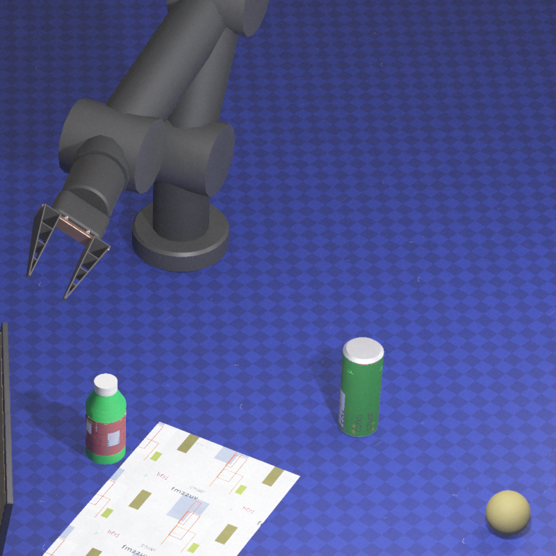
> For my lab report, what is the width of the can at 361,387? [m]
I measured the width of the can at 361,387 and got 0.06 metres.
0.06 metres
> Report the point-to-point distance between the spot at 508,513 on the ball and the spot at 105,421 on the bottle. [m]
0.62 metres
